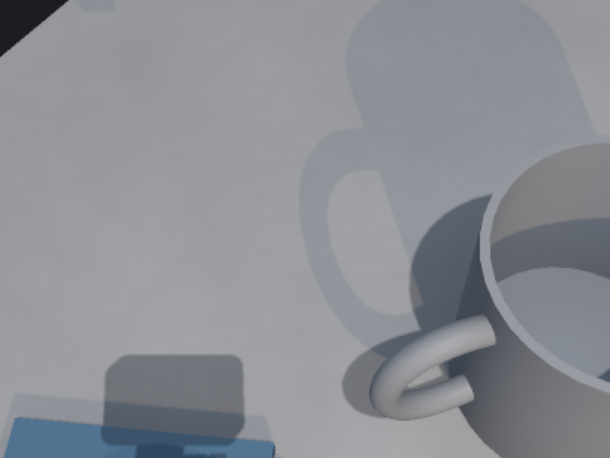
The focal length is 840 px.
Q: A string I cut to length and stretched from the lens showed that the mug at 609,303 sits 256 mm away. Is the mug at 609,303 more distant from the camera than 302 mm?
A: No
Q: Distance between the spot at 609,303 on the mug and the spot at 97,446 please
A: 158 mm
